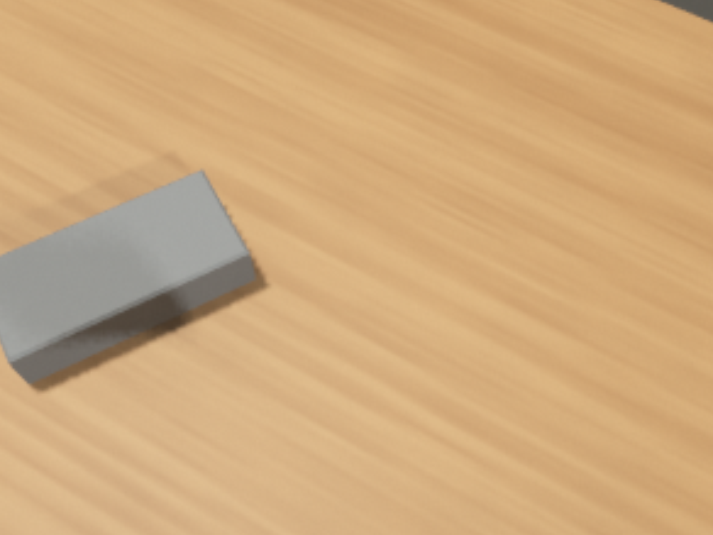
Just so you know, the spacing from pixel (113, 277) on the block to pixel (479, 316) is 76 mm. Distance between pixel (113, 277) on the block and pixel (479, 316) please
76 mm.
